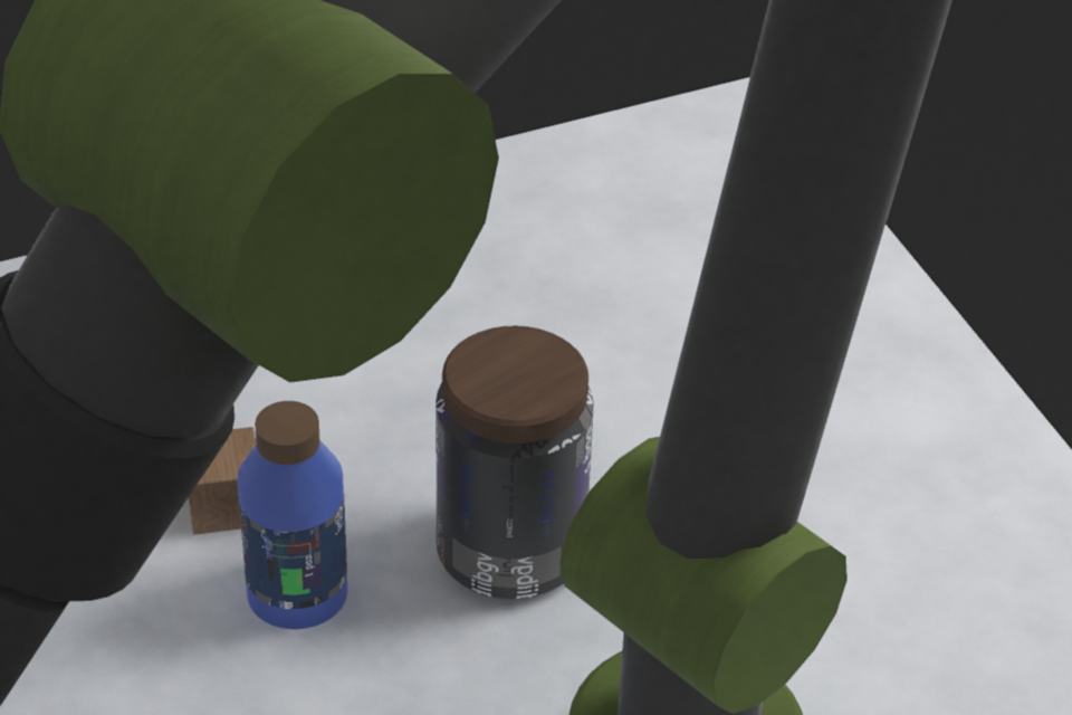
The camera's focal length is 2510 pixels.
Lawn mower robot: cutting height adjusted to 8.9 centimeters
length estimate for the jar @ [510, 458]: 13.7 centimeters
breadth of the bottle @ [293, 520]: 4.9 centimeters
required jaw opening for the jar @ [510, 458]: 7.4 centimeters
